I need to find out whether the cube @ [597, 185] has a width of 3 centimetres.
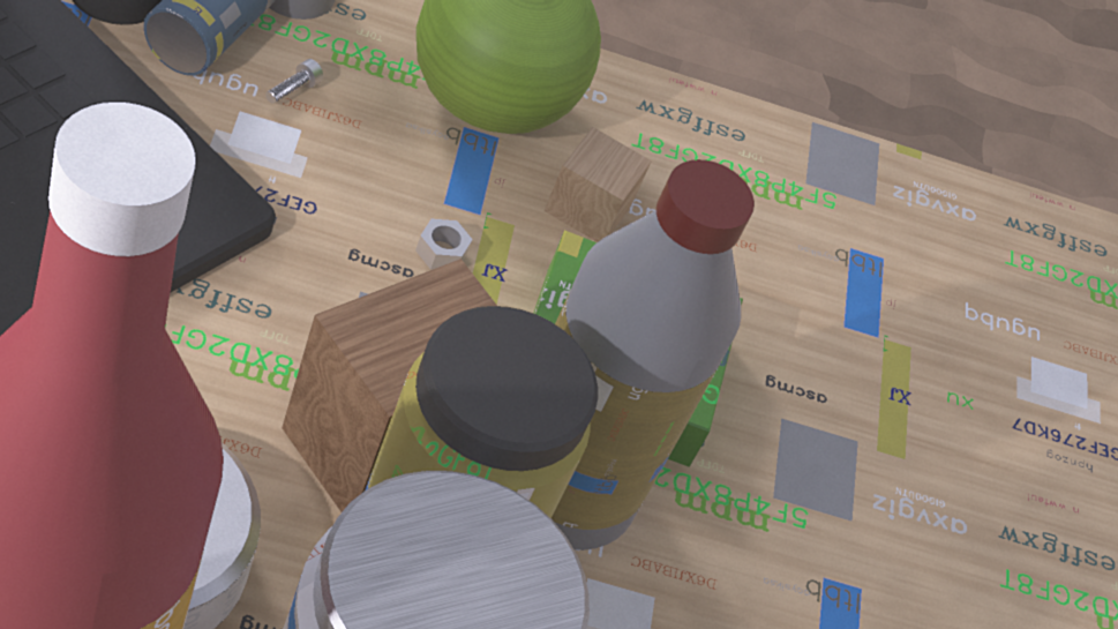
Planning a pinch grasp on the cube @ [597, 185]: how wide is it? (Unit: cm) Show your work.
Distance ≈ 87.0 cm
Edges: (563, 166), (630, 205)
Span in the image = √((630 − 563)² + (205 − 166)²) = 78 px
Focal length ≈ 2060 px
Real span = distance × span in the image ÷ focal length = 87.0 × 78 ÷ 2060 = 3.3 cm
